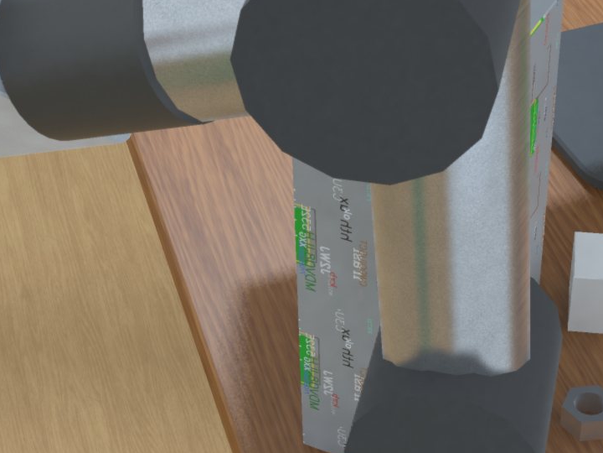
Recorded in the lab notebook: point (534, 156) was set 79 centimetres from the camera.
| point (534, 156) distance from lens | 79 centimetres |
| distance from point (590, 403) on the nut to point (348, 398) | 13.1 centimetres |
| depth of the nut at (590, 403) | 80.7 centimetres |
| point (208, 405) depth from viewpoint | 199.7 centimetres |
